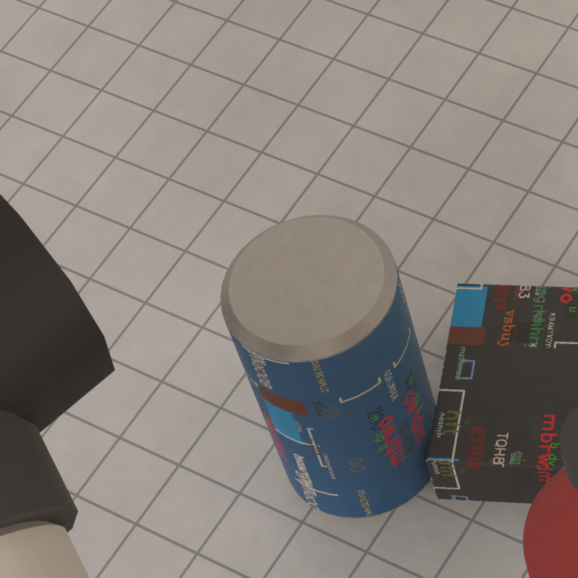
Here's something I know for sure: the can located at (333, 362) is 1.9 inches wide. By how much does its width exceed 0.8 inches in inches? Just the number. 1.1
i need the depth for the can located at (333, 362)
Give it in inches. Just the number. 23
